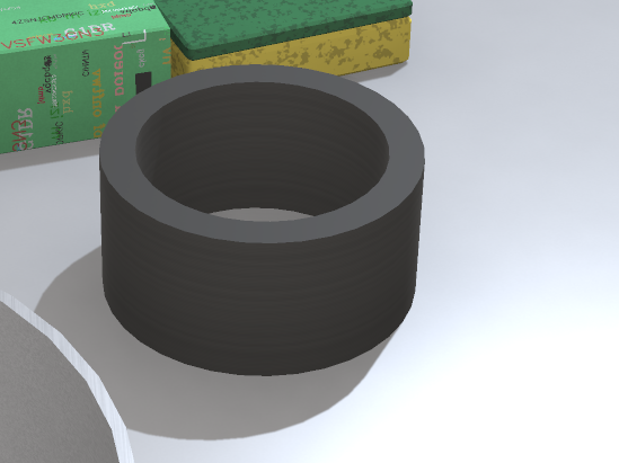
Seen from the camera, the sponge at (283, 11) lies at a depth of 30.8 inches.
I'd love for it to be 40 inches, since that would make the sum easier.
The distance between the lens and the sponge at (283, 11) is 30.8 inches.
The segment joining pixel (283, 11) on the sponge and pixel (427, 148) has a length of 2.8 inches.
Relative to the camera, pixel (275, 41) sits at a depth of 30.5 inches.
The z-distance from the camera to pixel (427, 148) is 30 inches.
